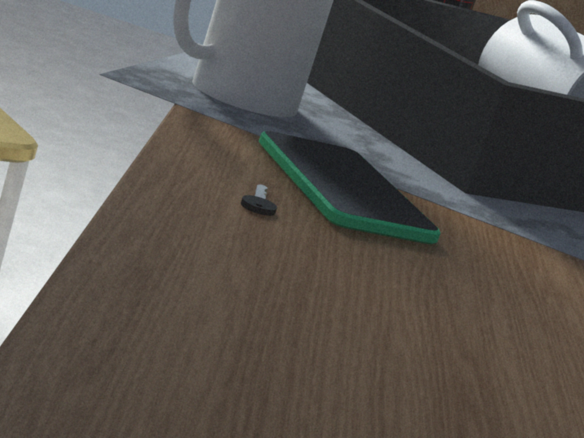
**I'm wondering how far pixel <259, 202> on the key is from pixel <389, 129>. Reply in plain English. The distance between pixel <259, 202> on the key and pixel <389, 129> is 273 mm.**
A string stretched from pixel <259, 202> on the key to pixel <389, 129> would measure 273 mm.

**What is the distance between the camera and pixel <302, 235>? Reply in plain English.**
The range from the camera to pixel <302, 235> is 723 mm.

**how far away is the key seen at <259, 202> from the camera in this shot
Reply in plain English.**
Seen from the camera, the key seen at <259, 202> lies at a depth of 741 mm.

